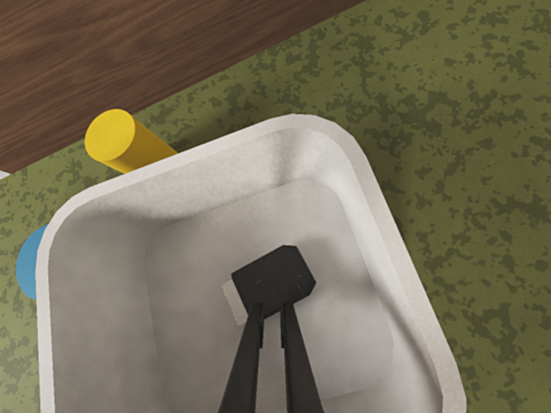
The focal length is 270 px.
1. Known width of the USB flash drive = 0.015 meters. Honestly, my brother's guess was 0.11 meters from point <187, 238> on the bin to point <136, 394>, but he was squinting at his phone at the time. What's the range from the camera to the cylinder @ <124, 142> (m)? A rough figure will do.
It's roughly 0.14 meters from the lens.
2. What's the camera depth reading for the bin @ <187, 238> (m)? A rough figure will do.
Around 0.17 meters.
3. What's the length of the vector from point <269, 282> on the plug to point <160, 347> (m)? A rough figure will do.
Looks like 0.08 meters.
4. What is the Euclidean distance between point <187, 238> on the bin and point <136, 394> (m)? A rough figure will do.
0.08 meters or so.
